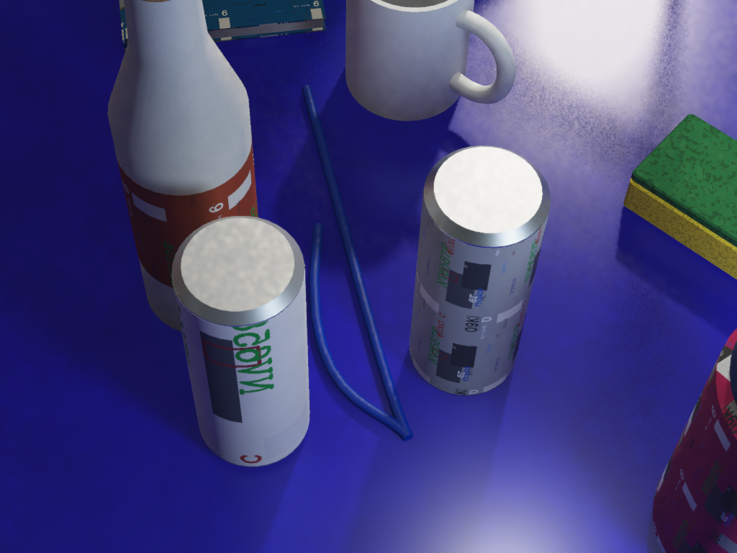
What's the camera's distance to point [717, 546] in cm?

About 55 cm.

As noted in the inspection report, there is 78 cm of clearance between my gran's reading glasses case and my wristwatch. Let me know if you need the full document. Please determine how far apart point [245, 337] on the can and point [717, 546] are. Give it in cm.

About 21.4 cm.

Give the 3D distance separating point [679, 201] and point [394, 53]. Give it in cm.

About 16.7 cm.

